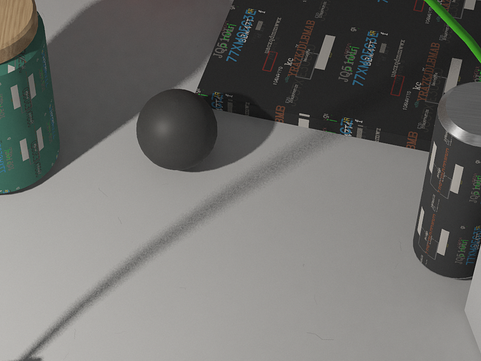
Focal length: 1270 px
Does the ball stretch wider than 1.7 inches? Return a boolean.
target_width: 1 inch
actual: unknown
True
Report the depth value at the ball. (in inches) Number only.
33.7
